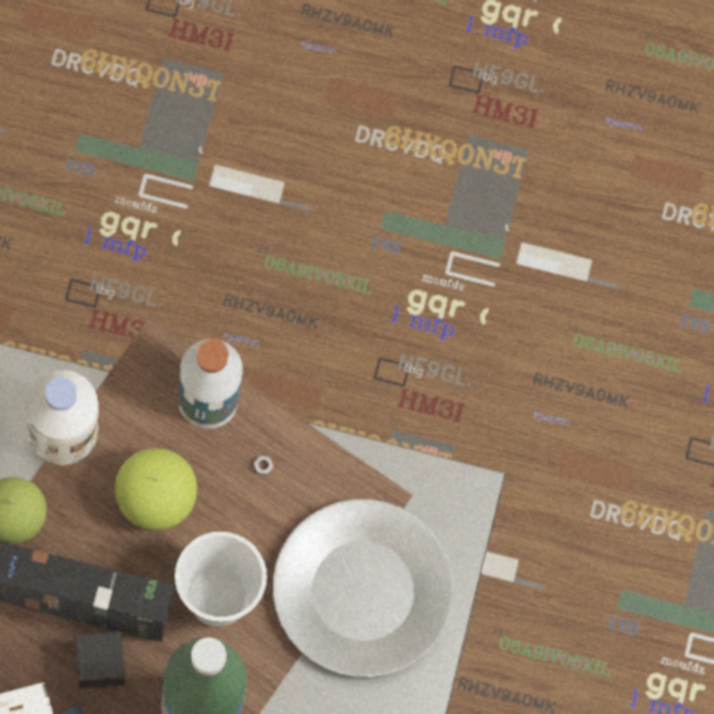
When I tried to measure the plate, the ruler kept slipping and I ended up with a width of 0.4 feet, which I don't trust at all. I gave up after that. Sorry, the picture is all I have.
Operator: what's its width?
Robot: 0.6 feet
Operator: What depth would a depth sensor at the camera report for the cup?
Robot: 13.1 feet
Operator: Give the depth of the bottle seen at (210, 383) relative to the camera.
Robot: 12.8 feet
